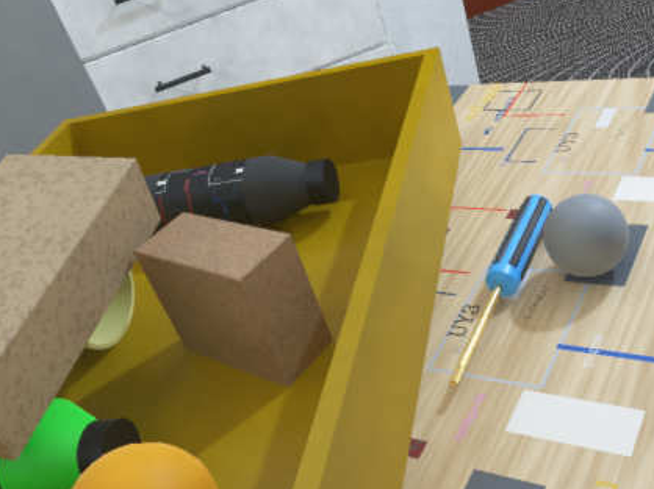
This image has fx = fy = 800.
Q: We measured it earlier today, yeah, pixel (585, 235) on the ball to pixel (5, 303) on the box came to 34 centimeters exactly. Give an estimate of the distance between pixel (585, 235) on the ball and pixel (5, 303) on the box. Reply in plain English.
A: It's 34 centimeters.
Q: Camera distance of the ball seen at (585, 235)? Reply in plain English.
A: The camera is 48 centimeters from the ball seen at (585, 235).
